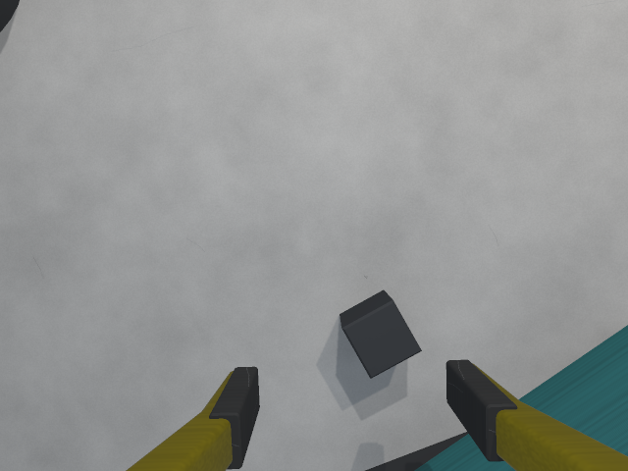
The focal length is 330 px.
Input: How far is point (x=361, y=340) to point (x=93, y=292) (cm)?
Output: 14cm
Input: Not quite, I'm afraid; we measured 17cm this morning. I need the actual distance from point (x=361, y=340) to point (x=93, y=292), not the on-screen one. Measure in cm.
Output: 17cm
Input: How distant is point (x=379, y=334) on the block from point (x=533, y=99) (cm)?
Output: 17cm
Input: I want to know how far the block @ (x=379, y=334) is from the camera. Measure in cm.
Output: 18cm
